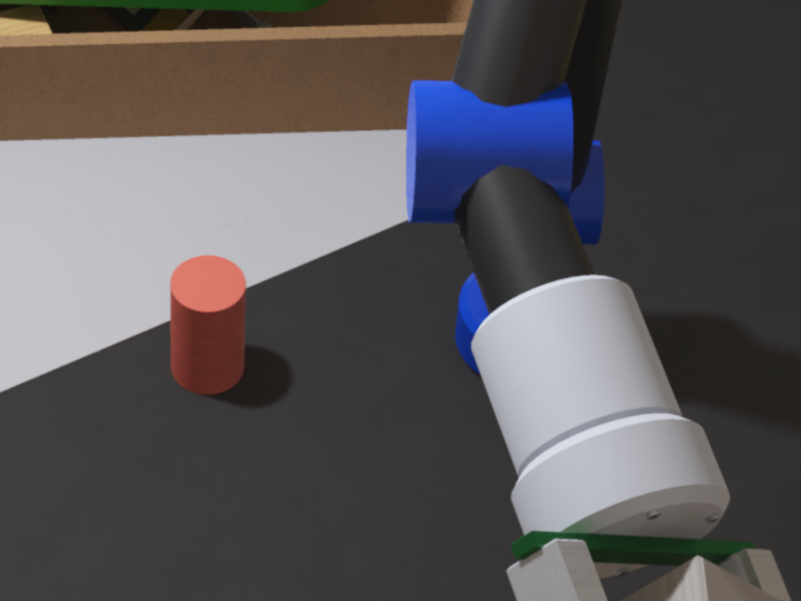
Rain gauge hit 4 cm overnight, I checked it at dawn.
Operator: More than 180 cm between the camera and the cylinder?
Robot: No
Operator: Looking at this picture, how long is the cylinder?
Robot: Roughly 8 cm
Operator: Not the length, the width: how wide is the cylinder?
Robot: Roughly 4 cm
